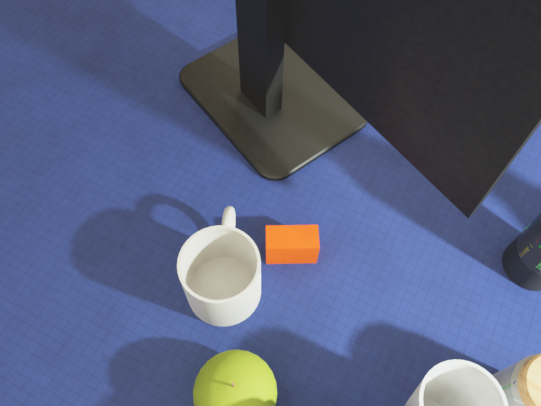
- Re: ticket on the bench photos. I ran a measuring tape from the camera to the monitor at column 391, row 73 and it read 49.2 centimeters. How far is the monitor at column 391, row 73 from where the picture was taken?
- The stated value is 49.2 centimeters.
